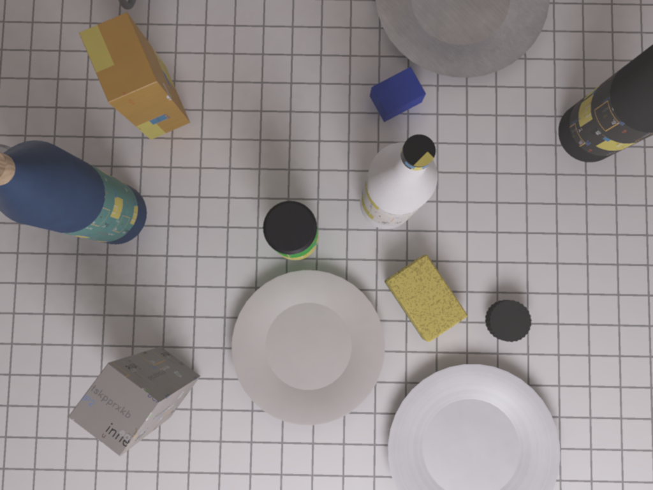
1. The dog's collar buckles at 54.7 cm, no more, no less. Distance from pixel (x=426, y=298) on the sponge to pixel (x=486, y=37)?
Roughly 39 cm in a straight line.
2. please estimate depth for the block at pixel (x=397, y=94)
That's 80.2 cm.
